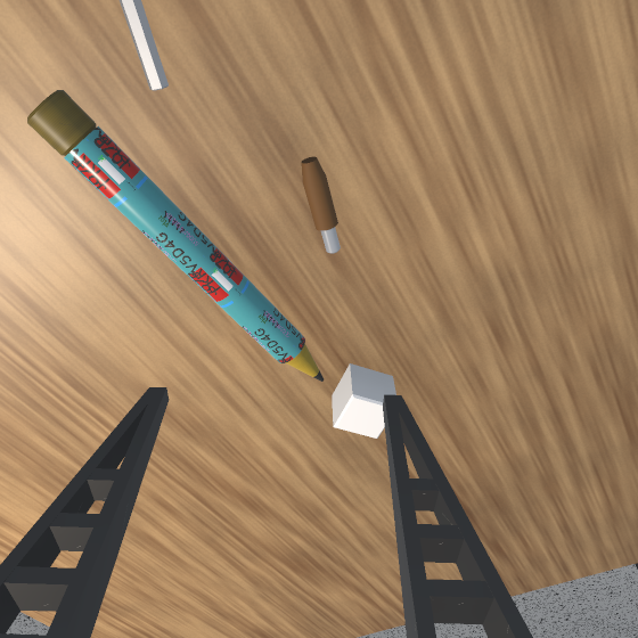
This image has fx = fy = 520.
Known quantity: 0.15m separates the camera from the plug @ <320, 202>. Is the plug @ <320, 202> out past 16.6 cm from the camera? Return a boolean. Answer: False
